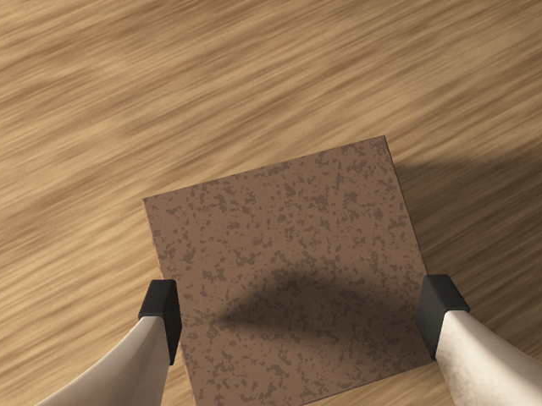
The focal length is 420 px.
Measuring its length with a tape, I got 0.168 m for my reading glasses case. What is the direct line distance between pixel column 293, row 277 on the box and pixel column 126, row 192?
0.11 m
